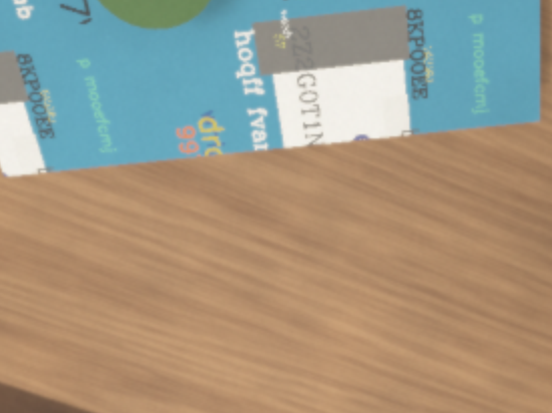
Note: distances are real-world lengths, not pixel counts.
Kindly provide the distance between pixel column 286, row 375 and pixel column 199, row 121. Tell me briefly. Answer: About 144 mm apart.
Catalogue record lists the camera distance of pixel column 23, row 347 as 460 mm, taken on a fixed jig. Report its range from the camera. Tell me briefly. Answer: According to the information above, 460 mm.
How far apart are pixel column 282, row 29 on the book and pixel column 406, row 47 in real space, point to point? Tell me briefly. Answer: It comes to 48 mm.
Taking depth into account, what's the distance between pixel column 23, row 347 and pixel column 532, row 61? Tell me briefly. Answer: Straight line: 270 mm.
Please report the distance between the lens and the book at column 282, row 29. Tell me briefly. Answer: The depth is 363 mm.
